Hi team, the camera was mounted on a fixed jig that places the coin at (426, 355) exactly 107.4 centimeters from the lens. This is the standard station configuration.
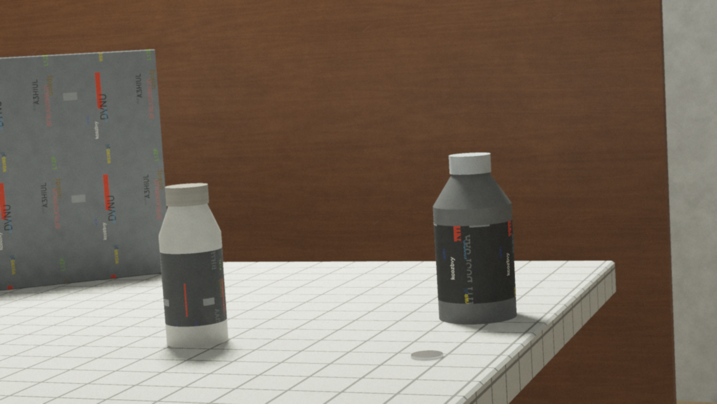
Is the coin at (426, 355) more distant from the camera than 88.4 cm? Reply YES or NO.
YES
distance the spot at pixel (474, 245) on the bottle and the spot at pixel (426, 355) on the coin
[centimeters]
15 cm
